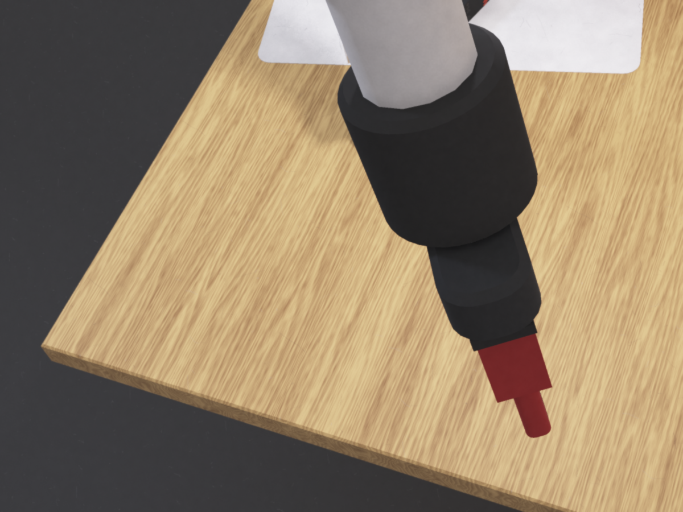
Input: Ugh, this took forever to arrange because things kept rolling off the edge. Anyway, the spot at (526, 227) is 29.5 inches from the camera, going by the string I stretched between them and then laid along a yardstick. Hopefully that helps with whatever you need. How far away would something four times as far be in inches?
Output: 118 inches
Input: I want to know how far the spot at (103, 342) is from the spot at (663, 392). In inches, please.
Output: 14.4 inches
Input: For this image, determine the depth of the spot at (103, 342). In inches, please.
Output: 29.5 inches
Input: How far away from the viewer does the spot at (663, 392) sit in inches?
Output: 26.2 inches
